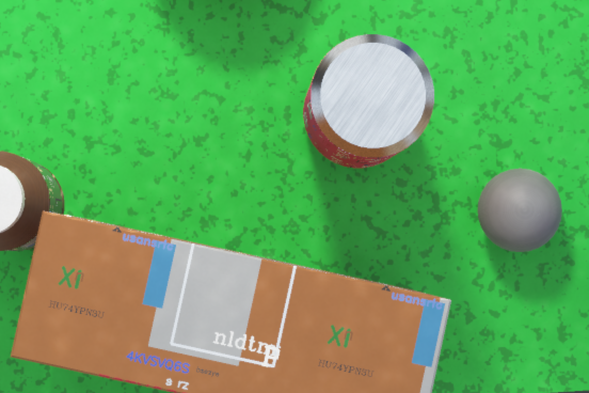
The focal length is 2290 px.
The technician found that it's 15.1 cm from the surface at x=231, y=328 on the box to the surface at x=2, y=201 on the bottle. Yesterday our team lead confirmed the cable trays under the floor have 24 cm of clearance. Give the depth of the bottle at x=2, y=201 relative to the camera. ~111.3 cm
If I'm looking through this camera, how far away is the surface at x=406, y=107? ~112.6 cm
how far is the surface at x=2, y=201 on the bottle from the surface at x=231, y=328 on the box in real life 15.1 cm
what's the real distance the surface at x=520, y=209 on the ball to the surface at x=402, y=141 ~13.2 cm
